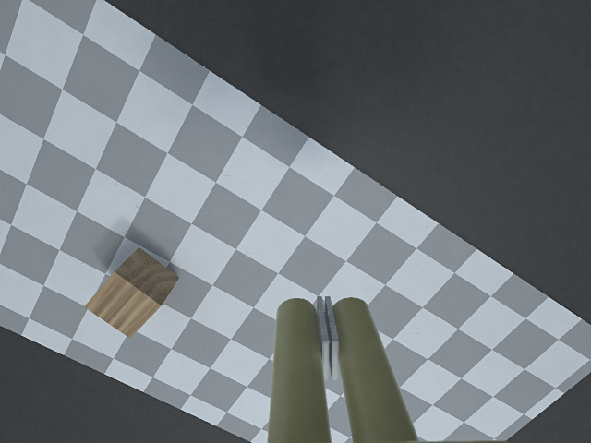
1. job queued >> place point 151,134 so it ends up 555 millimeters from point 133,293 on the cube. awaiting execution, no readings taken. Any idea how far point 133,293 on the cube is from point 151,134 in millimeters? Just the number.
89
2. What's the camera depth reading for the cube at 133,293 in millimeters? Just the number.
197
